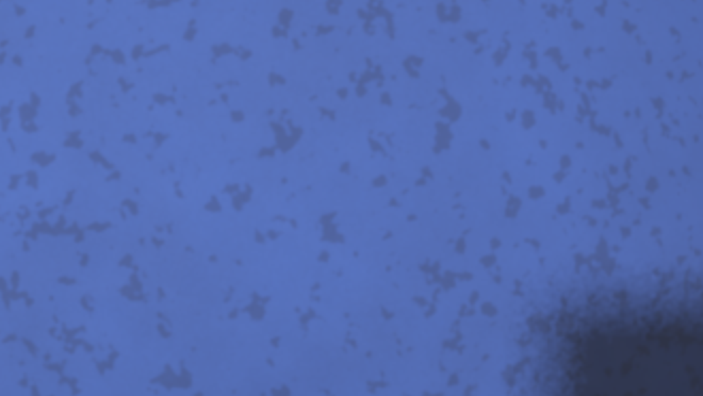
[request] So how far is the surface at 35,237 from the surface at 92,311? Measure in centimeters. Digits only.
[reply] 1.8
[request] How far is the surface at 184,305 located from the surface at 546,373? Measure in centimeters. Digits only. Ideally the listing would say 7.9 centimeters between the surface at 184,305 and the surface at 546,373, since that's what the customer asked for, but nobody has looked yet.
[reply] 7.7
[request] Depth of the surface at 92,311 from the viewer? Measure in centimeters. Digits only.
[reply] 11.3
